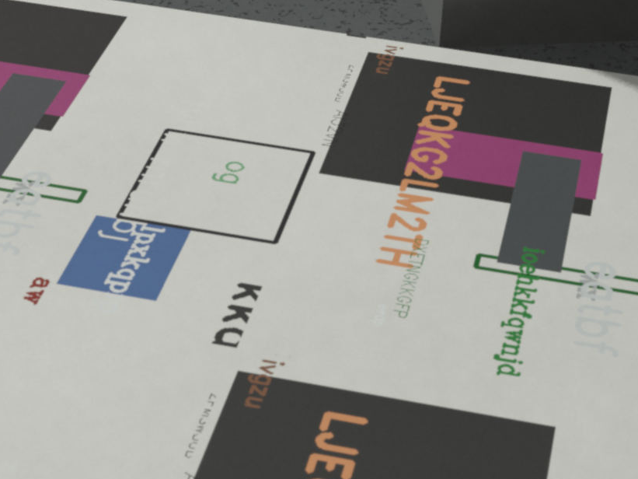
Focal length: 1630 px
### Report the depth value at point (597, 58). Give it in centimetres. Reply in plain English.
Maybe 36.7 cm.

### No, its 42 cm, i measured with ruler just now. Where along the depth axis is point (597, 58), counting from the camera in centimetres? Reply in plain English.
42 cm, as you mentioned.

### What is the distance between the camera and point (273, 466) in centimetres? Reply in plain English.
Depth: 28.2 cm.

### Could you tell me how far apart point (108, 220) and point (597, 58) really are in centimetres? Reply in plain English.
Straight line: 14.8 cm.

